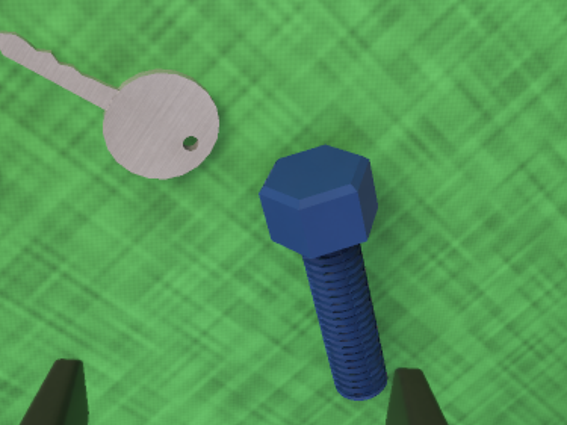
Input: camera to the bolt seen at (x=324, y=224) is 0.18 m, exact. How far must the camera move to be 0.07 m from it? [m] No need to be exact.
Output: 0.11 m
